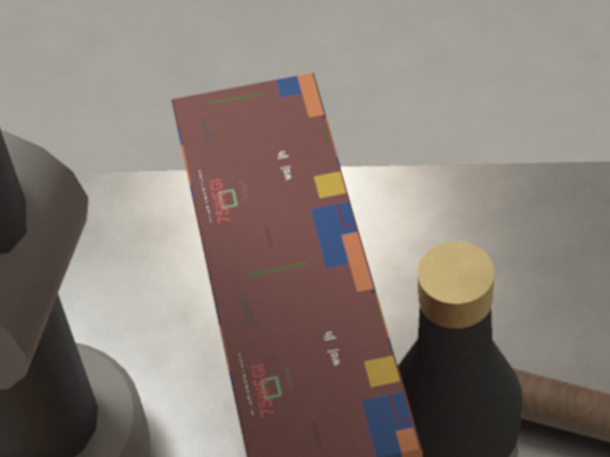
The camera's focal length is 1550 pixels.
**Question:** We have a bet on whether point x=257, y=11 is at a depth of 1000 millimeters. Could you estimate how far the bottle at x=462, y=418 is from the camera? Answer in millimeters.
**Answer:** The bottle at x=462, y=418 sits about 644 millimeters away.

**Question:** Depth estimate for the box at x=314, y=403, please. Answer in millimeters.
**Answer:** Maybe 531 millimeters.

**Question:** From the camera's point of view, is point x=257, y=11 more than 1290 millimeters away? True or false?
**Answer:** True.

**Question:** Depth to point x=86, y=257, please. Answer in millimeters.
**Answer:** 913 millimeters, roughly.

